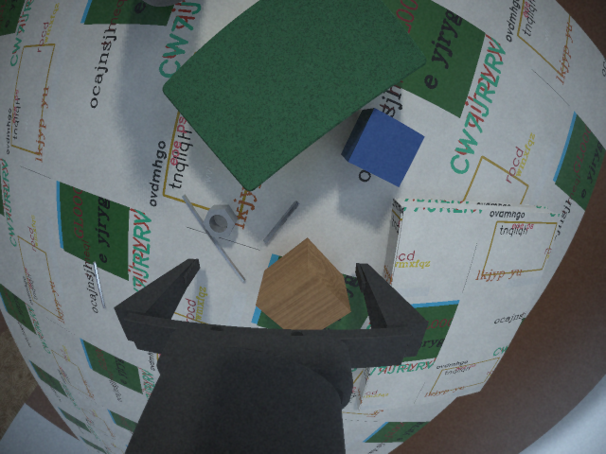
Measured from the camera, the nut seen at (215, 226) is 0.18 m away.
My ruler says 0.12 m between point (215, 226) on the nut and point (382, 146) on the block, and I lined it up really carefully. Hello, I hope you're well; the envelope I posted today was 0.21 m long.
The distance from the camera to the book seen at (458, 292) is 0.19 m.
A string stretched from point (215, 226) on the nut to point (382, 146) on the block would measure 0.12 m.
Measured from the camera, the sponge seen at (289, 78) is 0.12 m away.
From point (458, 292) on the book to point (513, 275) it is 0.06 m.
